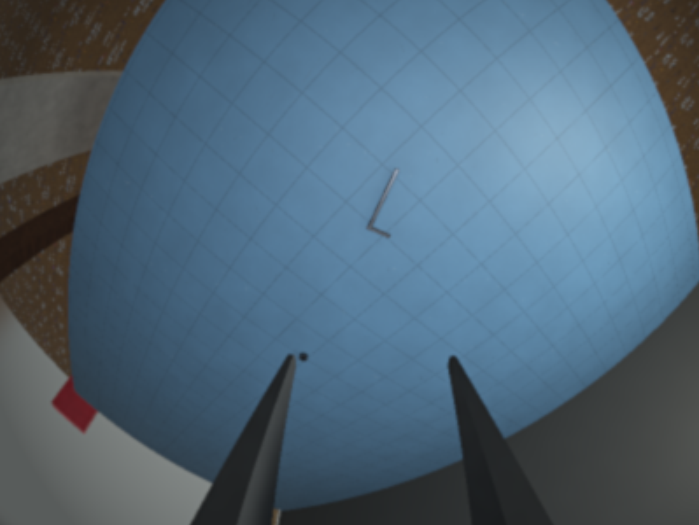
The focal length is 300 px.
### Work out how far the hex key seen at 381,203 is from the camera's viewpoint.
0.319m.

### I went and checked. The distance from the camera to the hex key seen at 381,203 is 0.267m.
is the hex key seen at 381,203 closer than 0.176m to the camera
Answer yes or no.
No.

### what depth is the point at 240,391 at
0.43m.

